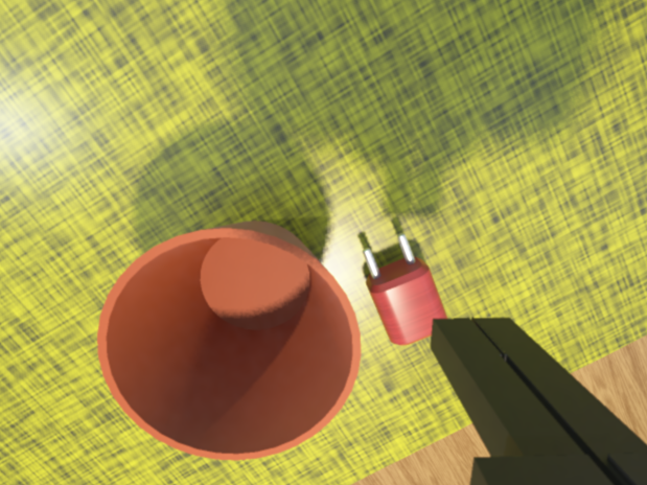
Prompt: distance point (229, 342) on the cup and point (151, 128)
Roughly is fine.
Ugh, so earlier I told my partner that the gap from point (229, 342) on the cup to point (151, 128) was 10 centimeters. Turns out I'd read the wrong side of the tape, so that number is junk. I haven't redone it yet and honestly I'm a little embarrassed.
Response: Approx. 11 centimeters

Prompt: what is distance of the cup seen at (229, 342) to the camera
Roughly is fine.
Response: Approx. 19 centimeters

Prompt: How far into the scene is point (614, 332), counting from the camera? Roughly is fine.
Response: Approx. 23 centimeters

